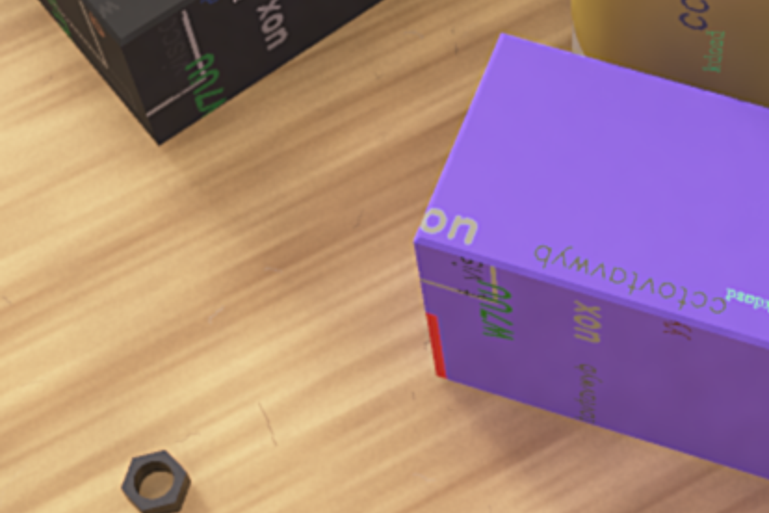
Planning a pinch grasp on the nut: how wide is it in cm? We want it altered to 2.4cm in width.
1.2cm
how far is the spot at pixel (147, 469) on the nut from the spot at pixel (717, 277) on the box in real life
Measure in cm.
10.6cm
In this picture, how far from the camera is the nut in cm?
32.6cm
